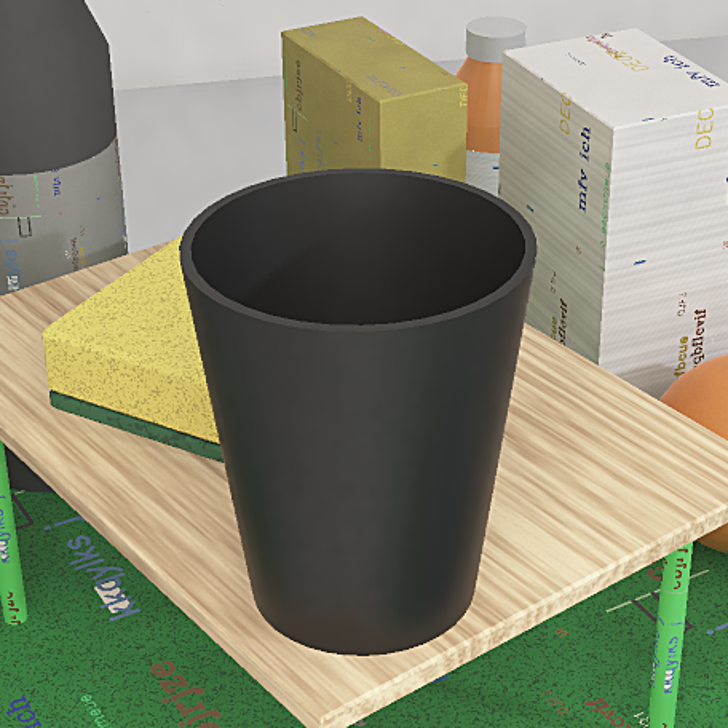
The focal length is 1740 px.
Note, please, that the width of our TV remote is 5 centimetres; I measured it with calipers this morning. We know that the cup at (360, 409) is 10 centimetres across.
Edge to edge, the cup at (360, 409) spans 10 centimetres.
